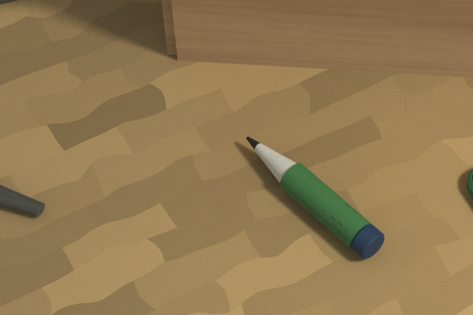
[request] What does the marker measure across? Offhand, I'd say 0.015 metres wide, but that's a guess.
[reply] 0.014 metres
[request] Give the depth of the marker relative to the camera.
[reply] 0.8 metres
